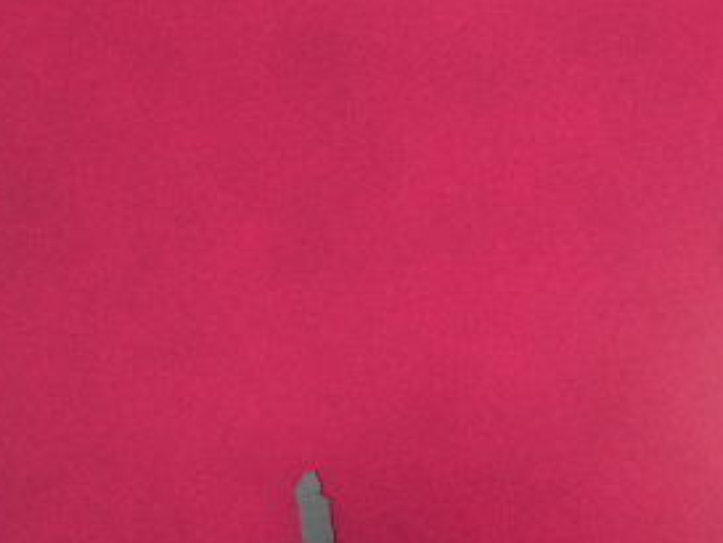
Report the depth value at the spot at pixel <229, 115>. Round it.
~0.24 m

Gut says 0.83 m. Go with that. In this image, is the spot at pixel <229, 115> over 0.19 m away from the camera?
yes

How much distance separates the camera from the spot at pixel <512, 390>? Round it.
~0.23 m

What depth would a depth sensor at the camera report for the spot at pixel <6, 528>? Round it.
~0.25 m

